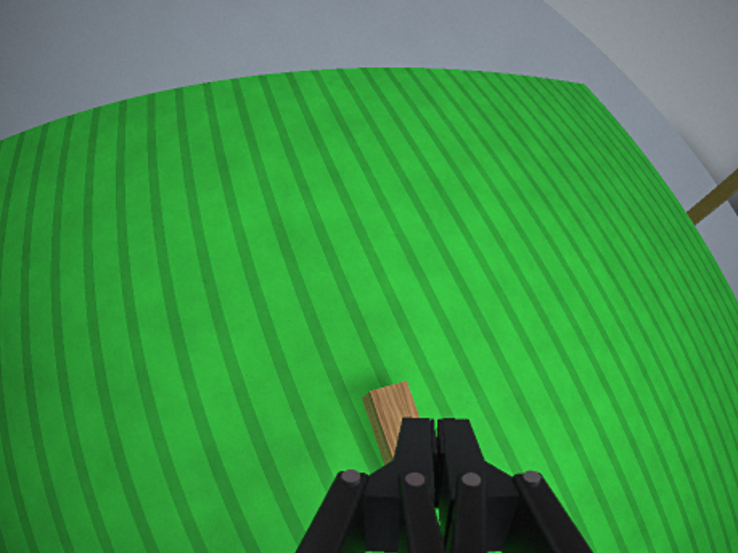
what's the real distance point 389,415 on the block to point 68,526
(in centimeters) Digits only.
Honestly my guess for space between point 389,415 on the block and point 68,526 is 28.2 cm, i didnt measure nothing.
33.8
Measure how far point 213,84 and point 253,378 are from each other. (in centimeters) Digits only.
45.9
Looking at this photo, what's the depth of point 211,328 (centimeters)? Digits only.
36.7
